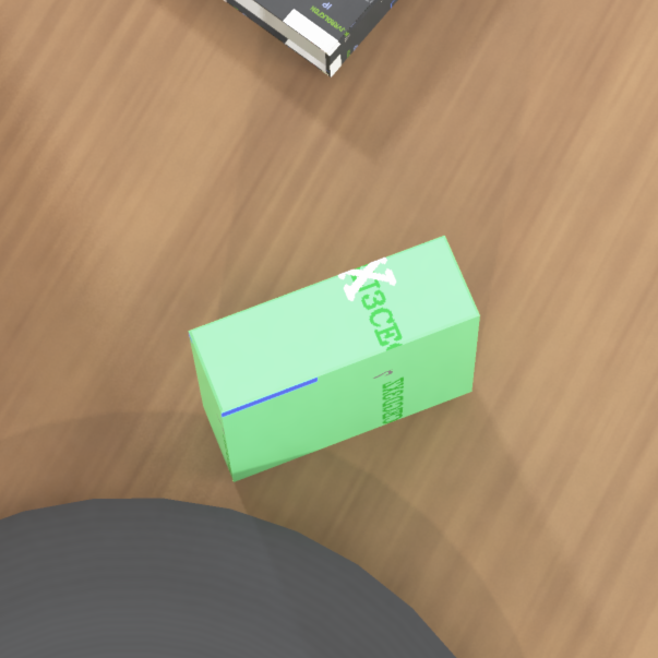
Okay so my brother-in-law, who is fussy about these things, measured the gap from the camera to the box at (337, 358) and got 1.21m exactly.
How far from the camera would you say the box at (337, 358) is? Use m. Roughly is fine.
1.21
